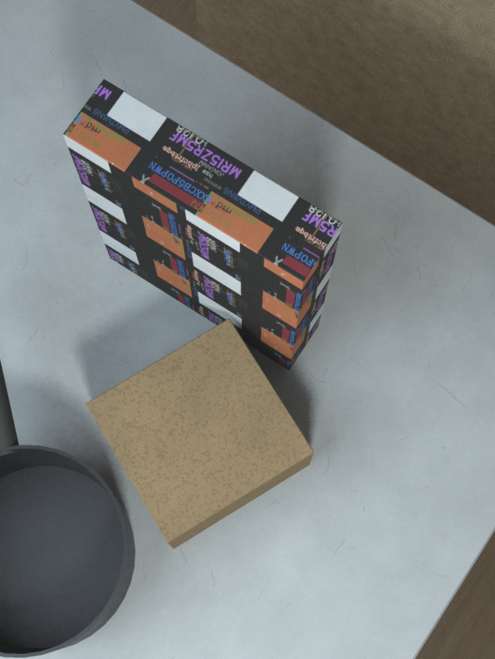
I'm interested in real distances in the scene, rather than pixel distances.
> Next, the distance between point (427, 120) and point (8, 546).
94 cm.
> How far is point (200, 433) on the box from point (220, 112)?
34.1 cm.
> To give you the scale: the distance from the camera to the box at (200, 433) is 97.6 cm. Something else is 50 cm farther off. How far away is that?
147.6 cm.
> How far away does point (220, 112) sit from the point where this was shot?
113.8 cm.
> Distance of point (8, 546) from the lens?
103.1 cm.
